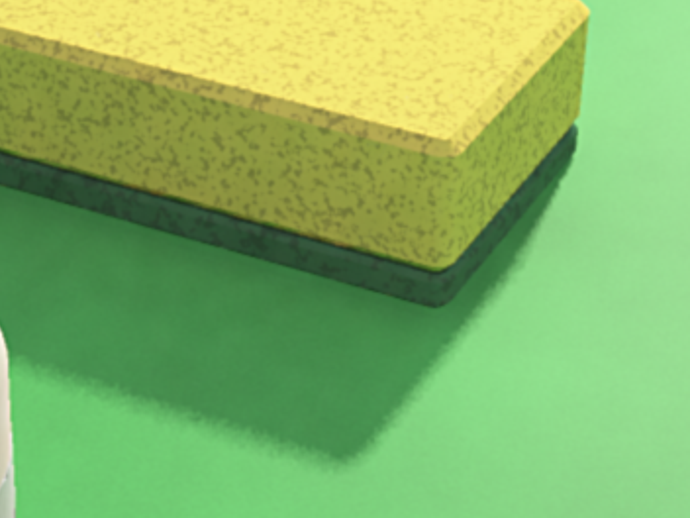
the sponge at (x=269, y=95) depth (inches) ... 14.3
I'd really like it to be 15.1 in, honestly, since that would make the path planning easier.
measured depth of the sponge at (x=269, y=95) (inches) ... 14.3
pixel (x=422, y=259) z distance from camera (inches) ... 14.3
